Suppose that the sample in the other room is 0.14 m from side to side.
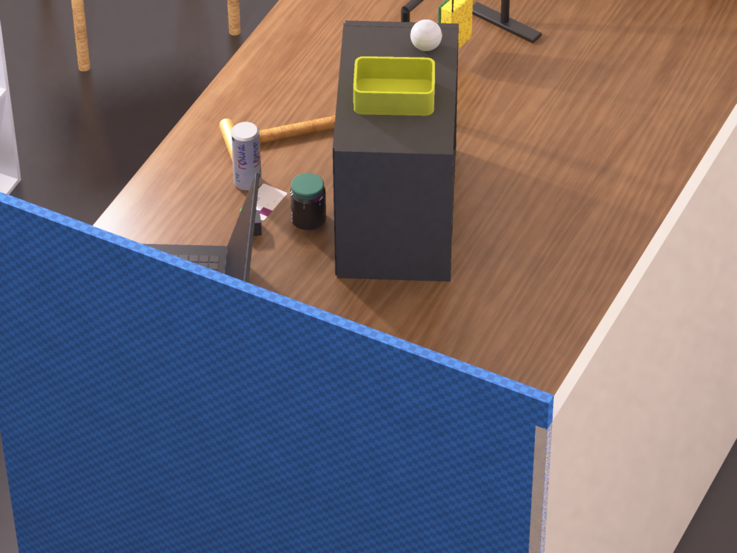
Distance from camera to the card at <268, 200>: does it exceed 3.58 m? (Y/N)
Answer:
Y
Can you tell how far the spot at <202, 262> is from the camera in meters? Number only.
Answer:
5.11
